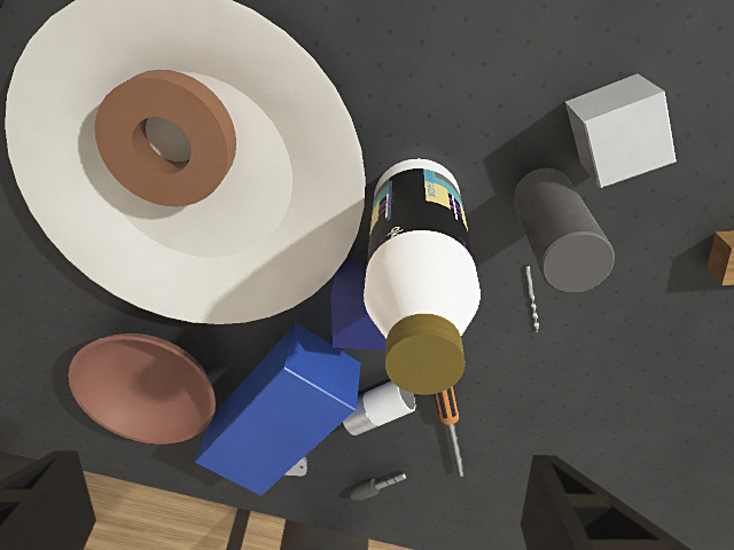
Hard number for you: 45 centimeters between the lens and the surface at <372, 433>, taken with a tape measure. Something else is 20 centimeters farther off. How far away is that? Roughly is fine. 65 centimeters
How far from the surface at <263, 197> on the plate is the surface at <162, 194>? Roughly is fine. Around 6 centimeters
